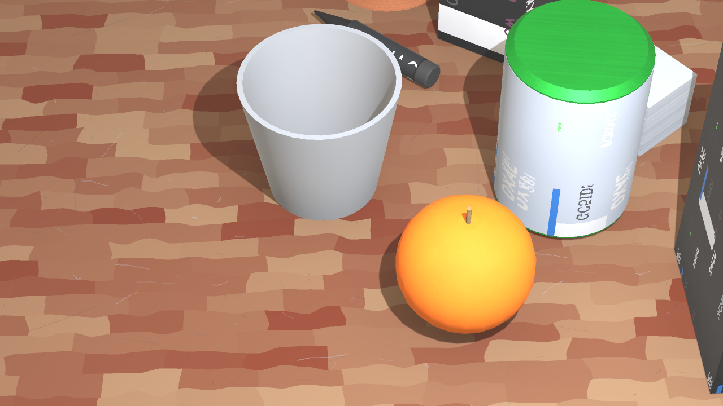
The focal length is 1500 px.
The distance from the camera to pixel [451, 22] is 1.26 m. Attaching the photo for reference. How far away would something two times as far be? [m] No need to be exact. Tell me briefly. It works out to 2.52 m.
